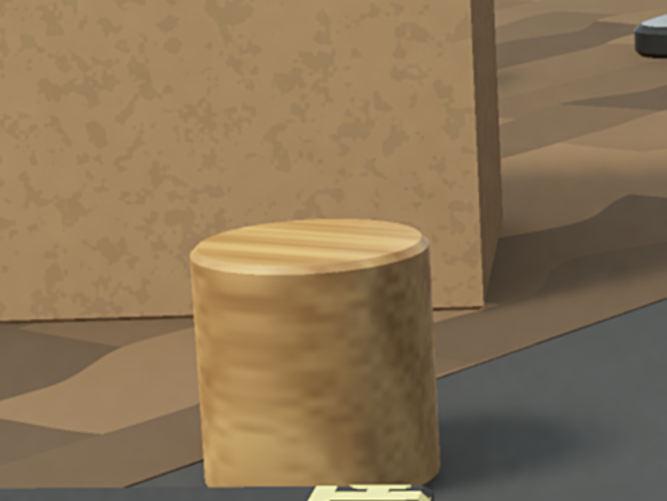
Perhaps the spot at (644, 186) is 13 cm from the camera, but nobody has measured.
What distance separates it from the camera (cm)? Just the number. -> 53.2
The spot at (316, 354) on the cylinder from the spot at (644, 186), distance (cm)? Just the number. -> 21.2
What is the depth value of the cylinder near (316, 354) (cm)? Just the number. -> 33.2
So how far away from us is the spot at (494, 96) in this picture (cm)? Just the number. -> 48.9
